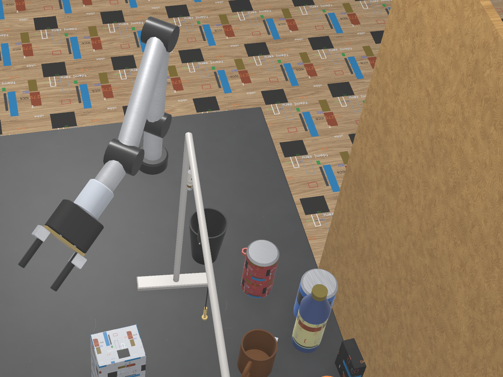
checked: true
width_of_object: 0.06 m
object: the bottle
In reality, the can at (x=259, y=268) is 0.07 m wide.
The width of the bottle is 0.06 m.
